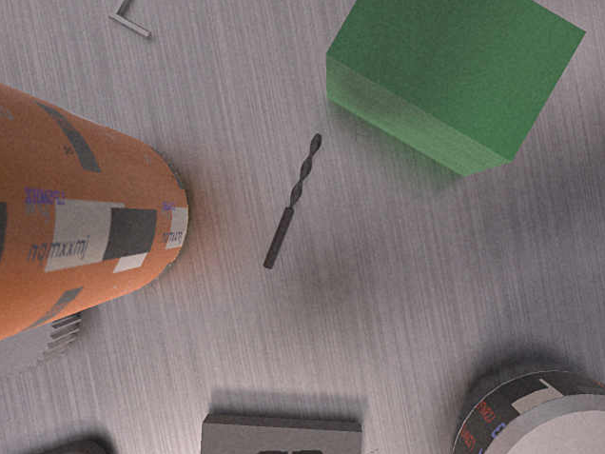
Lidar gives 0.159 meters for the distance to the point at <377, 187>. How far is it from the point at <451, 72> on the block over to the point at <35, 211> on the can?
It comes to 0.094 meters.
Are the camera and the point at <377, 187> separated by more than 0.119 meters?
yes
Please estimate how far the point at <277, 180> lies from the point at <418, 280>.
I get 0.058 meters.
